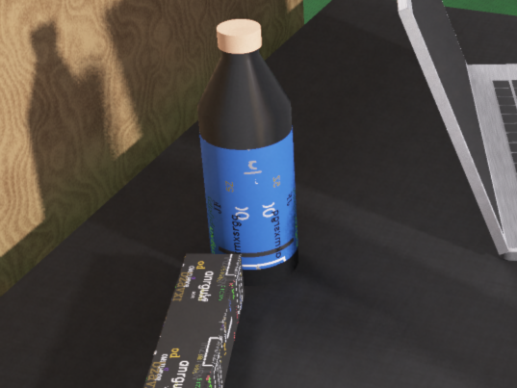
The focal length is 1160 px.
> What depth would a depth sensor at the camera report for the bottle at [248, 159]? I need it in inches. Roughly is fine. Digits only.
32
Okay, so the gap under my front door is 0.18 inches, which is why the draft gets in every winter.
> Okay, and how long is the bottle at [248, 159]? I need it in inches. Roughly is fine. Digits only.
8
